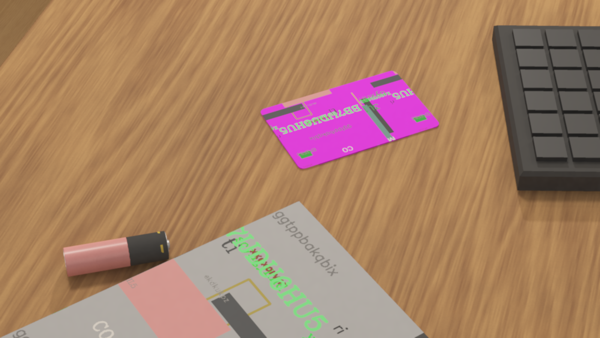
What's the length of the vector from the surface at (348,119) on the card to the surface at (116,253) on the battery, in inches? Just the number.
6.4
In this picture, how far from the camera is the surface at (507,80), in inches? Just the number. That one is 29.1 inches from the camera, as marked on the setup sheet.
29.1
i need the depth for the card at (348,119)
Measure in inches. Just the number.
28.9
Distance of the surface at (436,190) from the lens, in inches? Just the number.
27.3
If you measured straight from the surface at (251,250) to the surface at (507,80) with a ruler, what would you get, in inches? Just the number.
8.1
